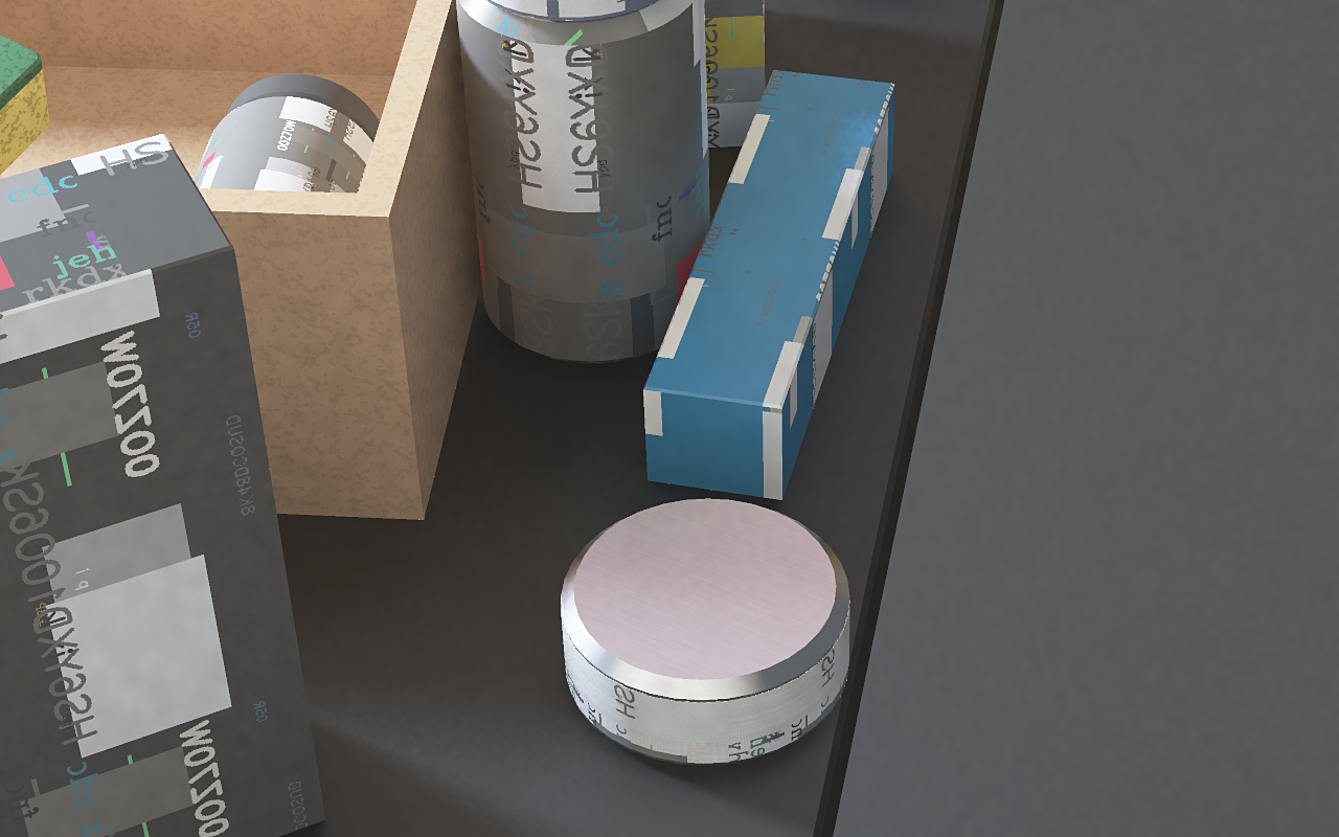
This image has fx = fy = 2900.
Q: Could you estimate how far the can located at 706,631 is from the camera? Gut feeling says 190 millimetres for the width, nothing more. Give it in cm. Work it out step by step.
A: Physical size ≈ 8.3 cm
Opposite edges: (563, 632), (848, 632)
Size in the image = 848 − 563 = 285 px
Depth = focal length × physical size / size in the image = 2900 × 8.3 / 285 = 84.5 cm
